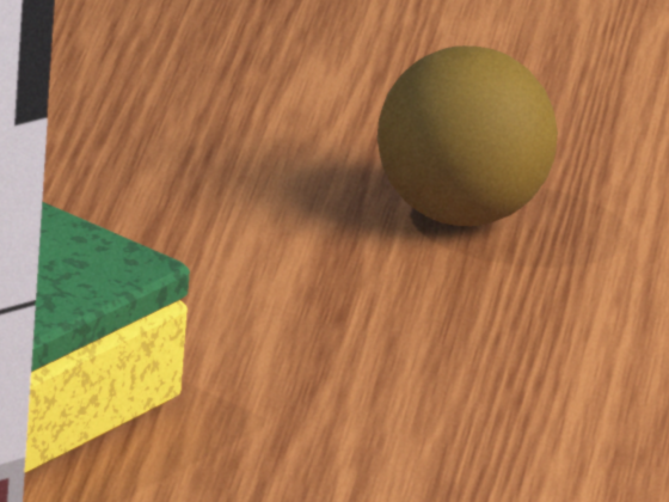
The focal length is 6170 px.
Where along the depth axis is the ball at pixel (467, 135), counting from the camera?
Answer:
~1086 millimetres
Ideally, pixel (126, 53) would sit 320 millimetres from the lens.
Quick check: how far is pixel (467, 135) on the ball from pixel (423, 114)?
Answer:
~9 millimetres
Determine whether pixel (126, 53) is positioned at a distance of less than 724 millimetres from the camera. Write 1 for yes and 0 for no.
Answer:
0
